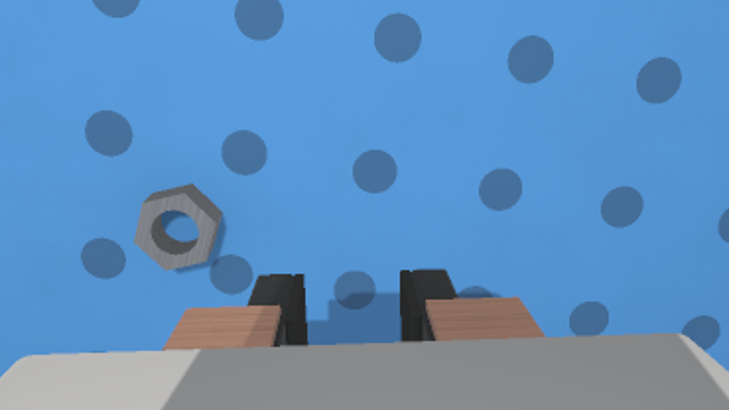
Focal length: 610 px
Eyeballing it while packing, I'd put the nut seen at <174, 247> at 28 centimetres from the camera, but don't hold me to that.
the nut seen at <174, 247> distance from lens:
27 centimetres
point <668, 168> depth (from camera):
28 centimetres
